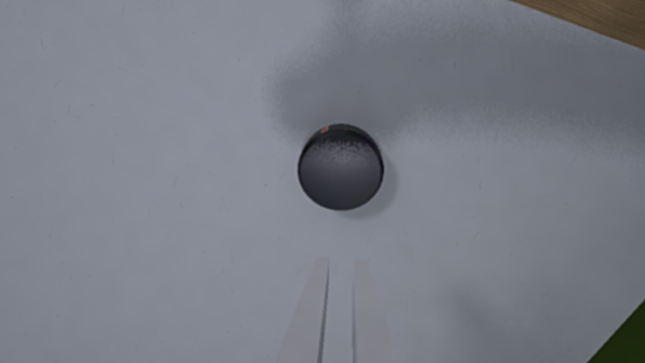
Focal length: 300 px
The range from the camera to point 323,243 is 360mm.
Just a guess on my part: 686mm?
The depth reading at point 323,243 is 360mm.
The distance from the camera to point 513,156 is 305mm.
